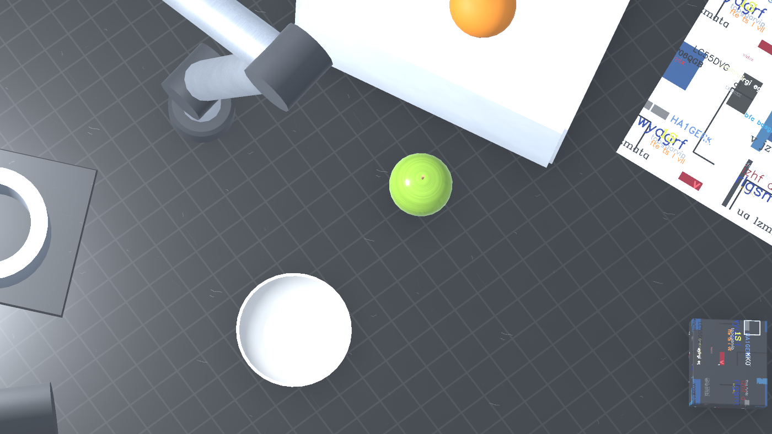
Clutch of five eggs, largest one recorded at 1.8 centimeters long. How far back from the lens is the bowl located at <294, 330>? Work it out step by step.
Real size ≈ 11.7 cm
Edges: (236, 329), (350, 329)
Size in the image = 350 - 236 = 114 px
Focal length ≈ 2790 px
Distance = focal length · real size / size in the image = 2790 · 11.7 / 114 = 286.3 cm
